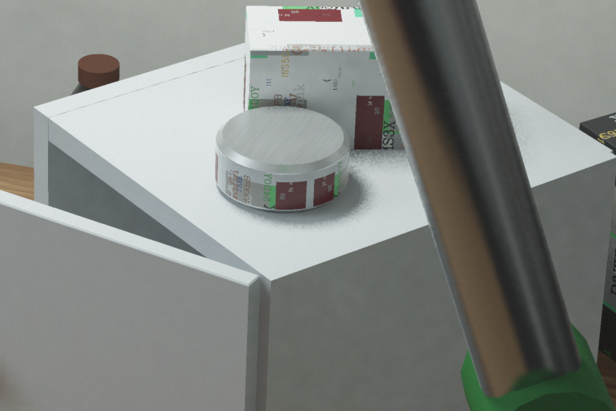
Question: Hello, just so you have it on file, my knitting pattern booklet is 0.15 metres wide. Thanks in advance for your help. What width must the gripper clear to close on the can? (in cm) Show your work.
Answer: Depth: about 202.5 cm
Edge pixels: (215, 157), (349, 161)
Size in the image = sqrt((349 - 215)^2 + (161 - 157)^2) = 134 px
Focal length: about 3220 px
Actual size = depth * size in the image / focal length = 202.5 * 134 / 3220 = 8.4 cm
